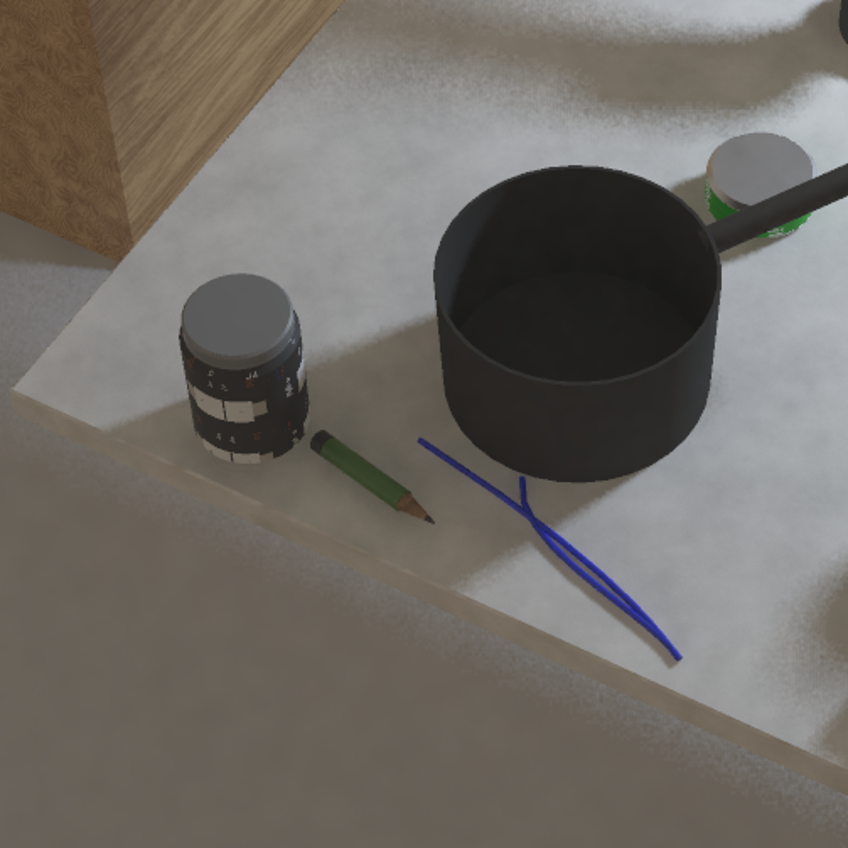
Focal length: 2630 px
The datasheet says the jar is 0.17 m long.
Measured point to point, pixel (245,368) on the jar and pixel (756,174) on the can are 0.56 m apart.
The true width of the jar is 0.1 m.
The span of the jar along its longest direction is 0.17 m.
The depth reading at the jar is 2.23 m.
